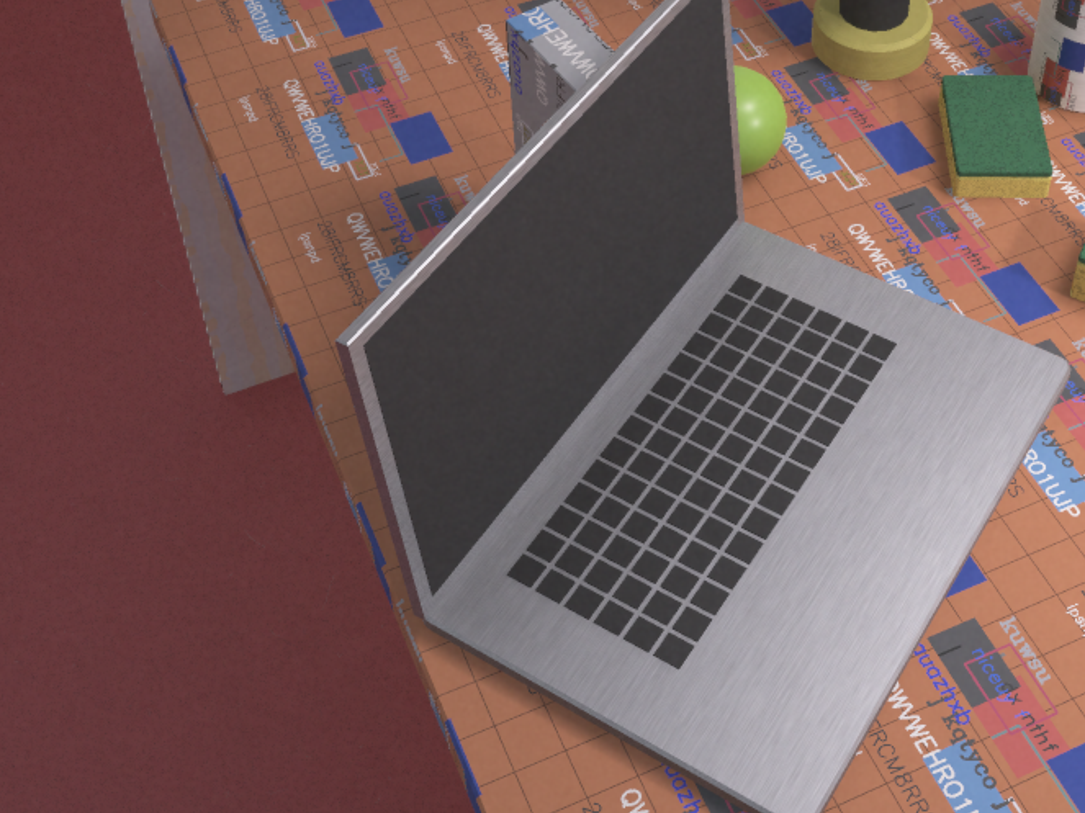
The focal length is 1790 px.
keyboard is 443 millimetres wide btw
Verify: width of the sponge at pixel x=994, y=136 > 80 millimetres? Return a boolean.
false
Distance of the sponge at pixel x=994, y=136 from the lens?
around 1228 millimetres
